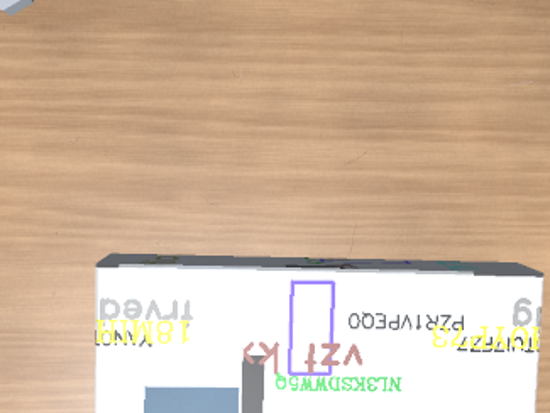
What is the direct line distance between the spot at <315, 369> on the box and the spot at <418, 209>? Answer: Approx. 5.7 centimetres.
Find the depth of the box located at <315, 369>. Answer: Approx. 17.7 centimetres.
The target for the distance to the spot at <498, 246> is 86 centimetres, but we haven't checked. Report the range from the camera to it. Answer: Approx. 19.7 centimetres.
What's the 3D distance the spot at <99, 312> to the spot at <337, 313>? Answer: Approx. 6.3 centimetres.
